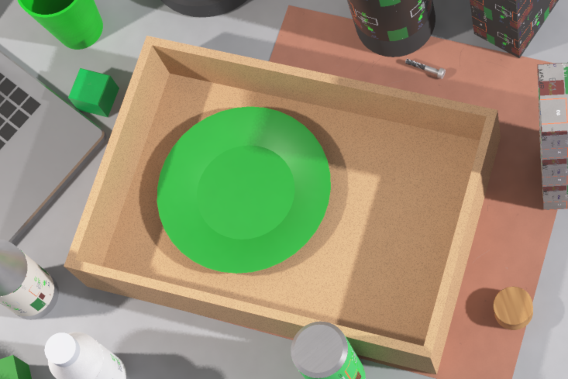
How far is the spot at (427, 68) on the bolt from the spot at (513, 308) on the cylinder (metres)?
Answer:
0.28 m
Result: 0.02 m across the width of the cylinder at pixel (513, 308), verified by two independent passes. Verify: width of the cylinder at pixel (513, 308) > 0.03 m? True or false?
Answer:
false
